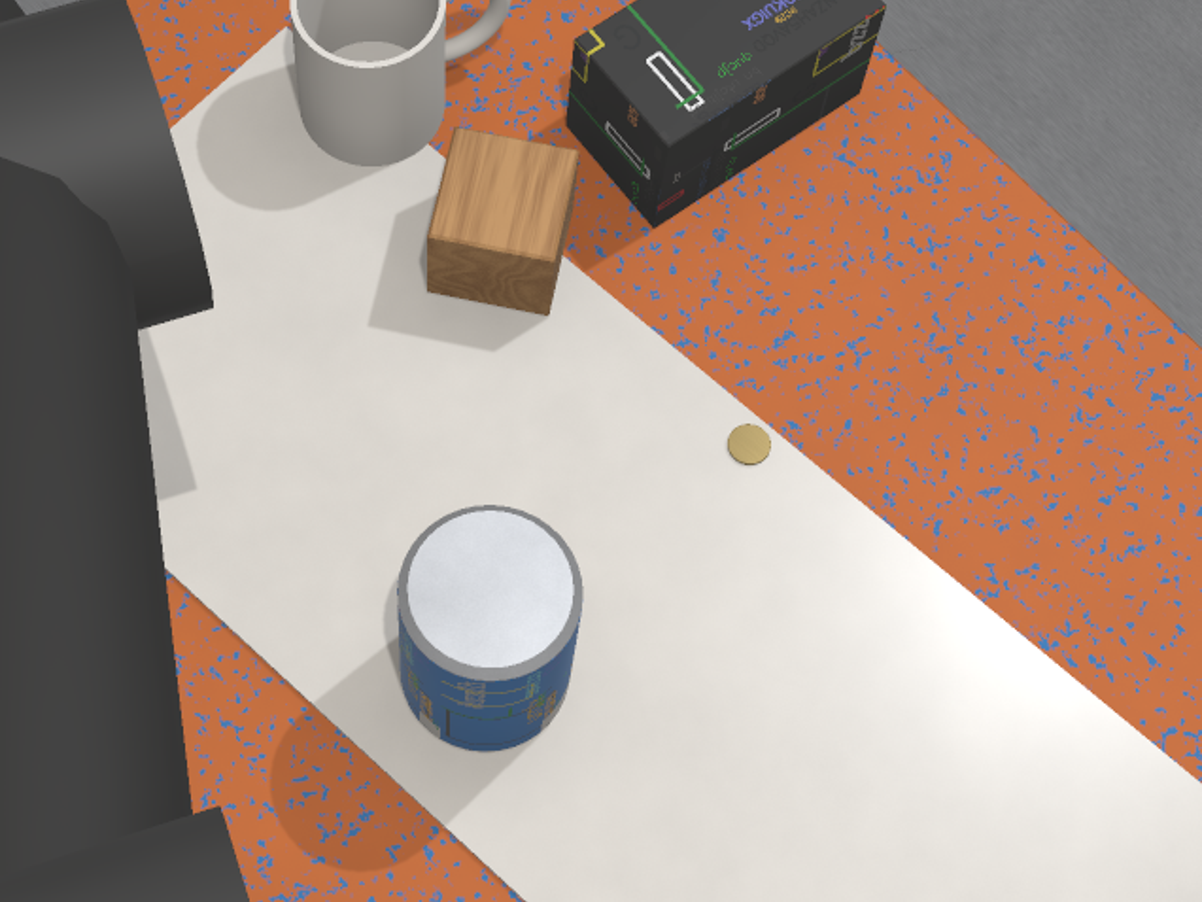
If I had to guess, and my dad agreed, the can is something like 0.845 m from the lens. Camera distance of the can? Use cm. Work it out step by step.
True size ~ 7.0 cm
Endpoints: (399, 628), (577, 628)
Size in the image = 577 - 399 = 178 px
Focal length ~ 2490 px
Depth = focal length * true size / size in the image = 2490 * 7.0 / 178 = 97.9 cm
